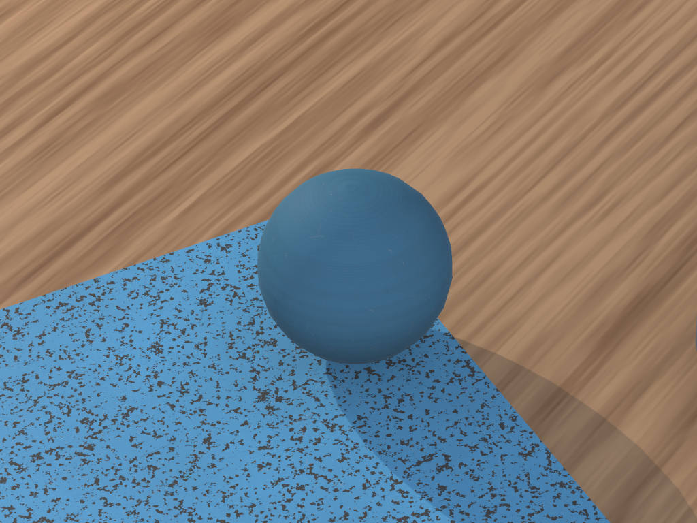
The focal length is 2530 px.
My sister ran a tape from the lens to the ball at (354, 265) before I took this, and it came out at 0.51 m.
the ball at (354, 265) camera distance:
0.51 m
